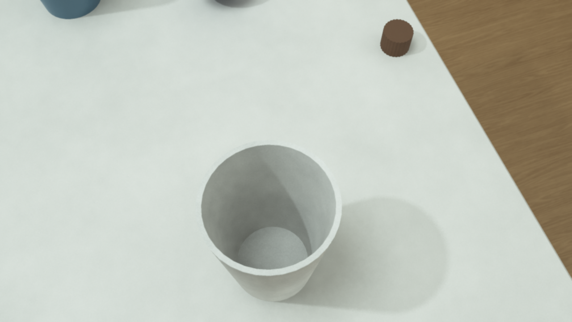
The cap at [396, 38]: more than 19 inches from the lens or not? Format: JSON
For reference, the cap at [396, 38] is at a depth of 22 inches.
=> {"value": true}
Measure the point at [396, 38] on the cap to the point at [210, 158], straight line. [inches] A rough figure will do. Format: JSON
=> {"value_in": 8}
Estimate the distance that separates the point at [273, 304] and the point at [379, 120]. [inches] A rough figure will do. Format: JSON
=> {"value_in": 8}
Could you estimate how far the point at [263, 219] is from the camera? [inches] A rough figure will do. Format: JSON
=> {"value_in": 19}
